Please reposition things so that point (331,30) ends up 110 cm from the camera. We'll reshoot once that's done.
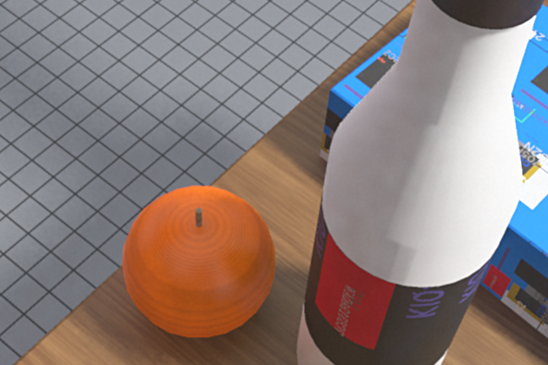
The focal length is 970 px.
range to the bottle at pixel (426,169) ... 26 cm
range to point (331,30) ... 136 cm
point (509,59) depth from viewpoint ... 24 cm
